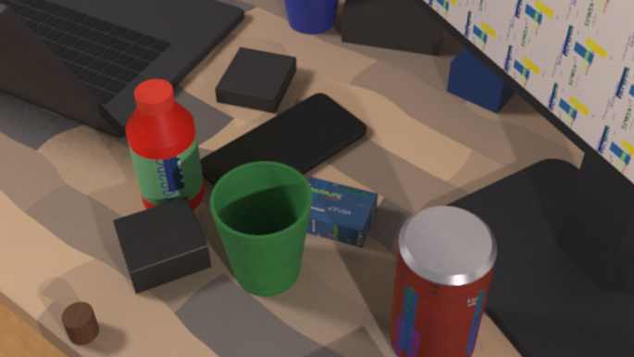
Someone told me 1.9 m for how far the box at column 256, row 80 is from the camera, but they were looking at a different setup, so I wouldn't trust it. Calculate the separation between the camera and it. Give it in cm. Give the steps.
Physical span ≈ 6.7 cm
Edges: (224, 73), (288, 86)
Span in the image = √((288 - 224)² + (86 - 73)²) = 65 px
Focal length ≈ 780 px
Depth = focal length × physical span / span in the image = 780 × 6.7 / 65 = 80.4 cm
